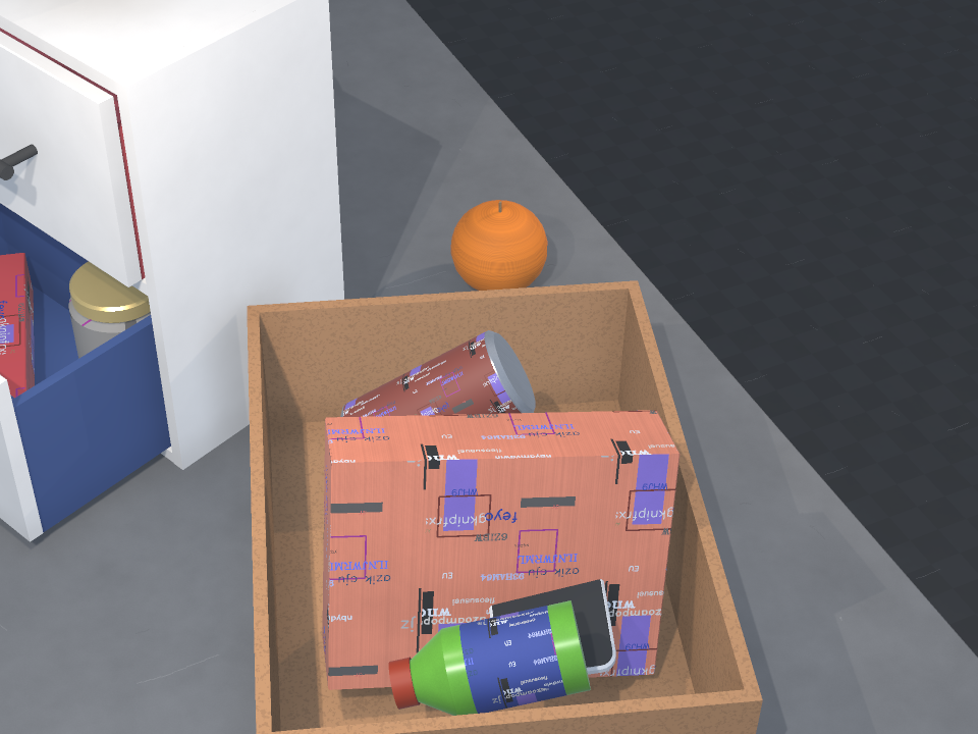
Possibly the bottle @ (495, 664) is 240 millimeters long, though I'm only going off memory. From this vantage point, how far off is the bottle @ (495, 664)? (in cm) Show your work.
Physical span ~ 12.0 cm
Endpoints: (391, 686), (581, 645)
Apparent span = sqrt((581 - 391)**2 + (686 - 645)**2) = 194 px
Focal length ~ 1670 px
Distance = focal length * physical span / apparent span = 1670 * 12.0 / 194 = 103.3 cm
